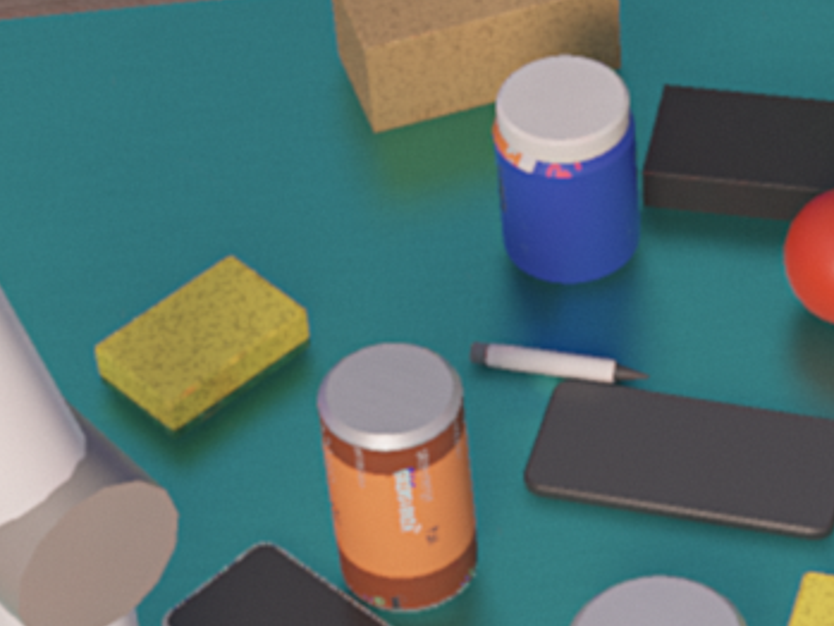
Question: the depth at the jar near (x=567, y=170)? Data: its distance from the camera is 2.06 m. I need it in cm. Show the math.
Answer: Depth = 206.0 cm (from the question)
So the depth is 206.0 cm.
